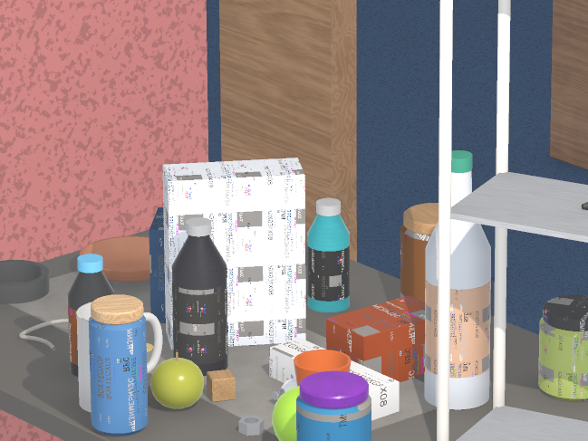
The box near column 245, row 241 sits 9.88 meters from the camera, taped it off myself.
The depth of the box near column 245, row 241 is 9.88 meters.
